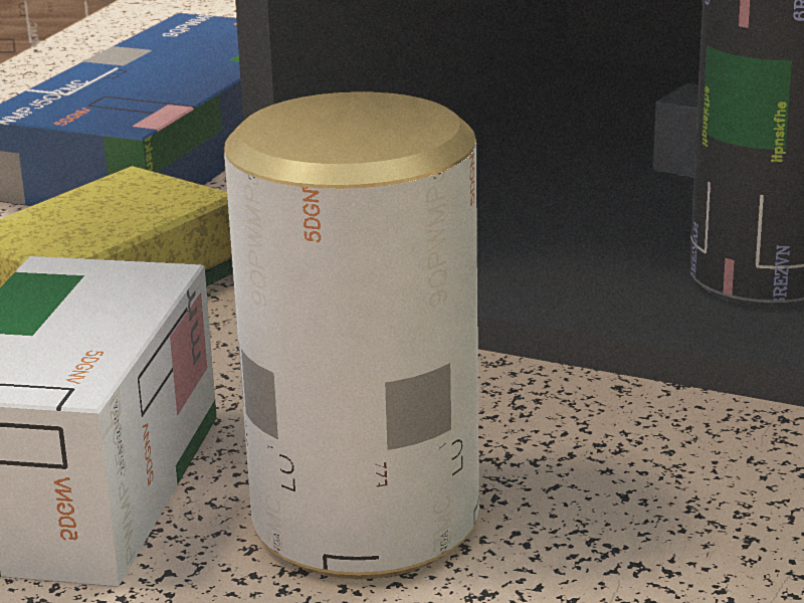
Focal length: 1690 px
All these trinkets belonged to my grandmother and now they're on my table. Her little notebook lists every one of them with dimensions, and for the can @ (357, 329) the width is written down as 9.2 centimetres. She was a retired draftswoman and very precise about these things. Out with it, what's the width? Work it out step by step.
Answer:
Real size = 9.2 cm, as given
Answer: 9.2 cm
